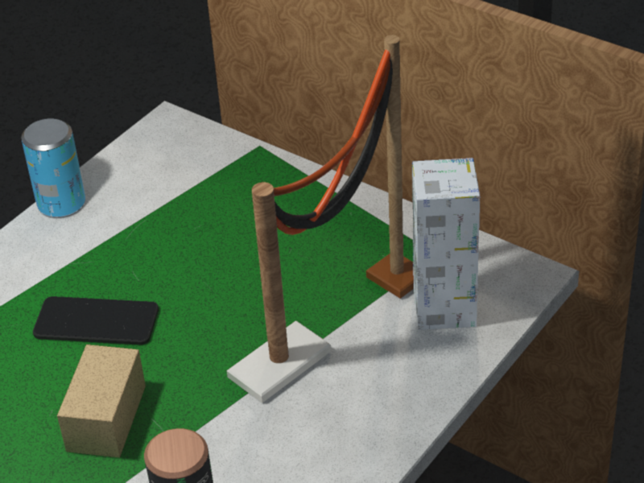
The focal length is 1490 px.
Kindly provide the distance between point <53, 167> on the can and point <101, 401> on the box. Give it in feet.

1.3

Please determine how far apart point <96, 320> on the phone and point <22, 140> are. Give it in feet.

0.9

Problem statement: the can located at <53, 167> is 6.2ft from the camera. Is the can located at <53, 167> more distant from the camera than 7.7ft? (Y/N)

N.

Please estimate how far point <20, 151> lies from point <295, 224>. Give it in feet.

5.2

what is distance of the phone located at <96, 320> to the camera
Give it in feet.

5.9

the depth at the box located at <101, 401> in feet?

5.3

